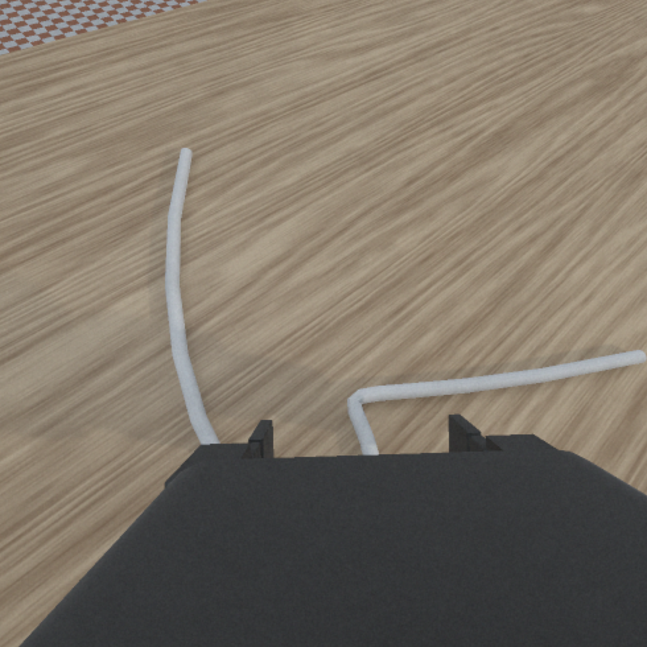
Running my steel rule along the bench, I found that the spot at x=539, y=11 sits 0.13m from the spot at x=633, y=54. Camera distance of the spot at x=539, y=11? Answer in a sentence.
The depth of the spot at x=539, y=11 is 0.463m.
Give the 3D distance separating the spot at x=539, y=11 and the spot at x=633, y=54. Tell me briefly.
Straight-line distance, the spot at x=539, y=11 to the spot at x=633, y=54: 0.13m.
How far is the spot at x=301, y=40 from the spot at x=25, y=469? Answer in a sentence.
In the real scene, the spot at x=301, y=40 and the spot at x=25, y=469 are separated by 0.447m, point to point.
